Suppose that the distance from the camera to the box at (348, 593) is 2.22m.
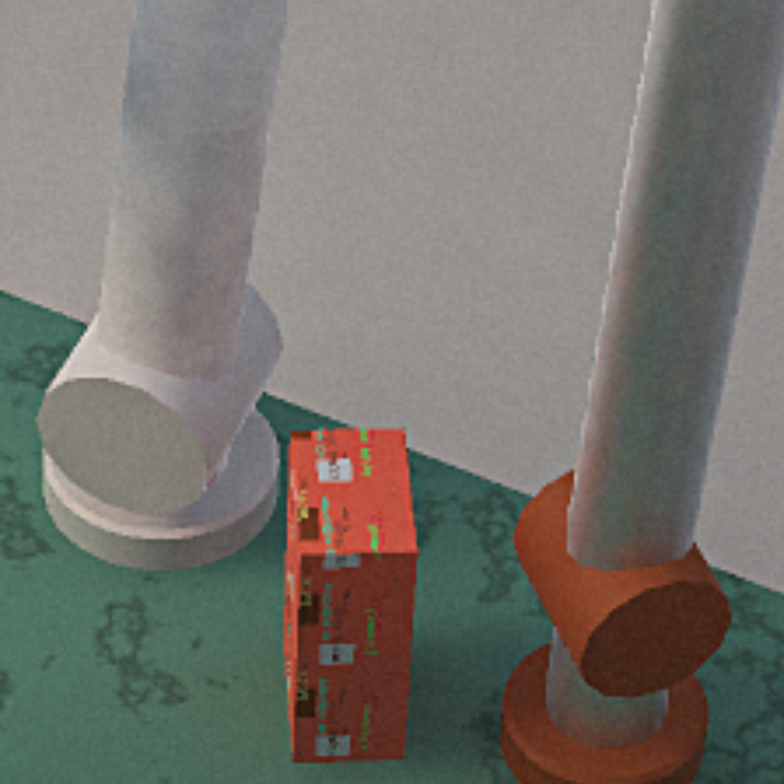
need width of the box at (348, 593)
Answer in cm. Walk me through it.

Distance from the camera ≈ 222.0 cm (given)
Edges: (285, 595), (414, 595)
Apparent span = 414 − 285 = 129 px
Focal length ≈ 4030 px
Physical span = distance from the camera × apparent span / focal length = 222.0 × 129 / 4030 = 7.1 cm
